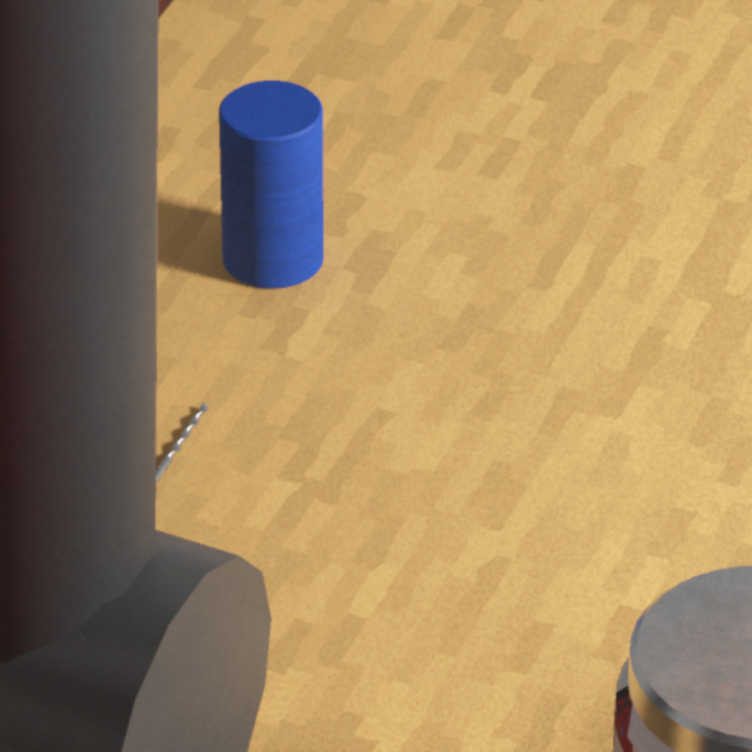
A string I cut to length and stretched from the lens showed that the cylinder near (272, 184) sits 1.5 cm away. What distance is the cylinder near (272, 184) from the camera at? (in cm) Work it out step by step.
1.5 cm can't be right, so I'll go by the picture.
Real size ≈ 7.5 cm
Edge pixels: (271, 80), (271, 288)
Size in the image = 288 - 80 = 208 px
Focal length ≈ 4200 px
Distance = focal length · real size / size in the image = 4200 · 7.5 / 208 = 151.4 cm
